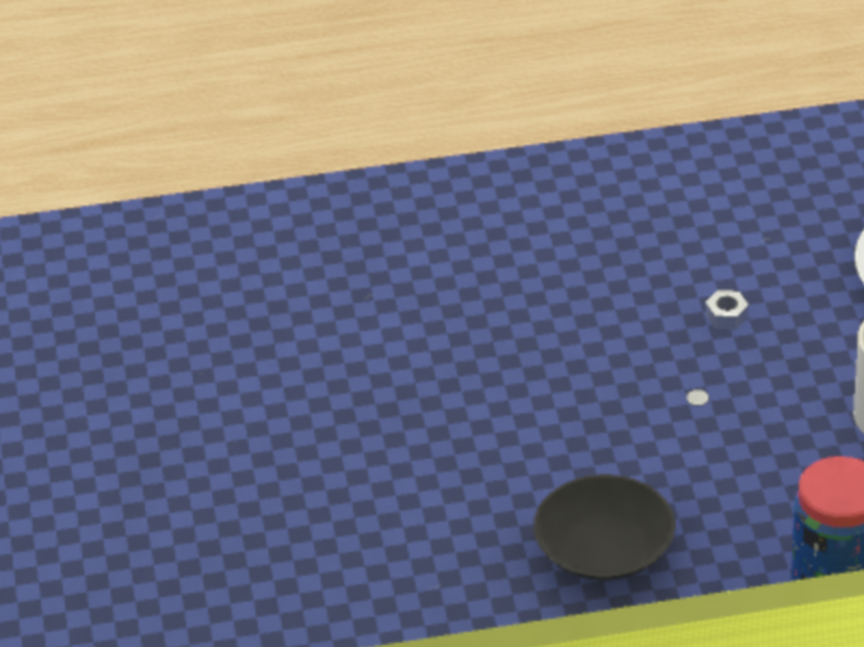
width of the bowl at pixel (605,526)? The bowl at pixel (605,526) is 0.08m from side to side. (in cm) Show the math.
Physical size = 8.0 cm, as given
So the width is 8.0 cm.
